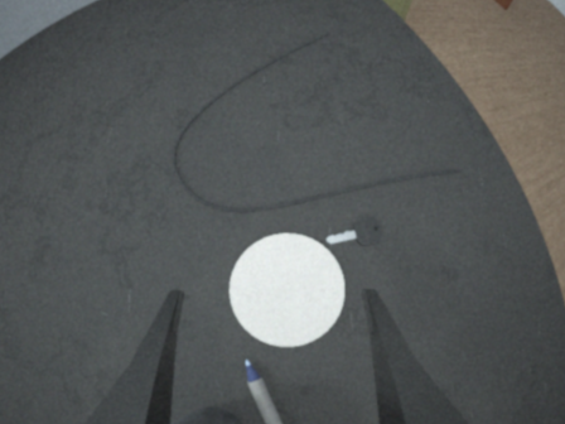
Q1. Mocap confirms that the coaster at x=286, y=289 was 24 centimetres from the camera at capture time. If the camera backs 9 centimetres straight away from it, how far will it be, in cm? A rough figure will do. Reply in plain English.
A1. That comes to 33 centimetres.

